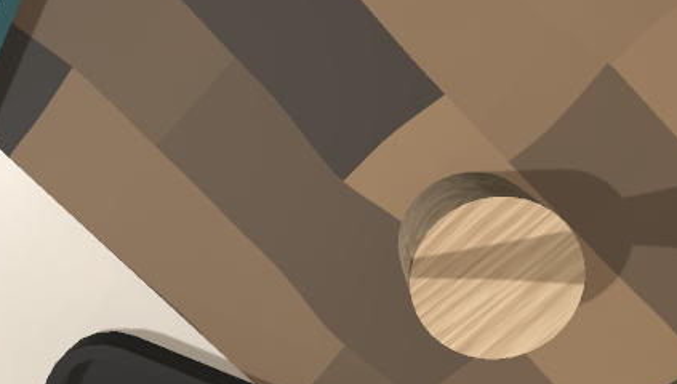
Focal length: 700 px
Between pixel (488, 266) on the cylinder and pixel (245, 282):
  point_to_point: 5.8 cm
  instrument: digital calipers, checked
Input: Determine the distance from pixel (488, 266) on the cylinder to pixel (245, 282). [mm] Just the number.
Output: 58
